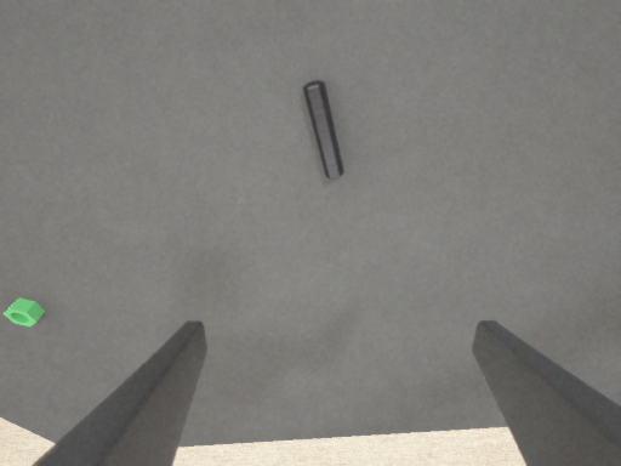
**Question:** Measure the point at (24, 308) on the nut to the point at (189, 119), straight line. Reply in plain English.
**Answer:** approx 0.207 meters

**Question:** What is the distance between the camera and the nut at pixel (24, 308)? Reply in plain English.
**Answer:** It's roughly 0.243 meters from the lens.

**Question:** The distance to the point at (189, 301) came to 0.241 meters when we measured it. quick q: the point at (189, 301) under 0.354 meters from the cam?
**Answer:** yep

